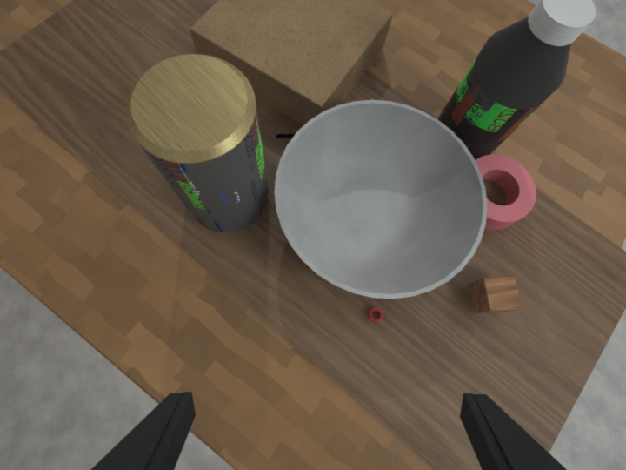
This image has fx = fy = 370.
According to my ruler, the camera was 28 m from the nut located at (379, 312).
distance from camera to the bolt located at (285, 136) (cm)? 31.9cm.
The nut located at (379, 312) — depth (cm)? About 27.9cm, going by the photo. Is 28 m a typo?
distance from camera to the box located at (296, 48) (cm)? 30.5cm.
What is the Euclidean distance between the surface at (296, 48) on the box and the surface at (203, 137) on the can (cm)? 16.6cm.
